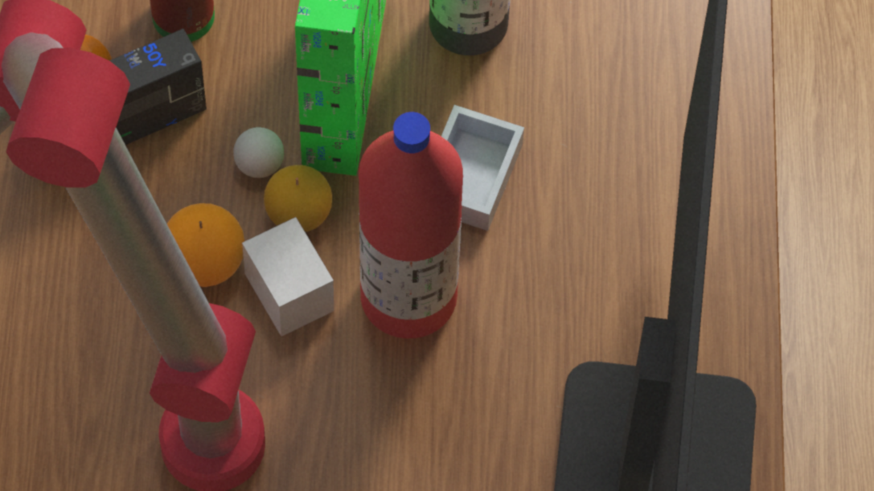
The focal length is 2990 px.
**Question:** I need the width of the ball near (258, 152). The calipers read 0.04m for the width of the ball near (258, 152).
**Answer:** 0.04m

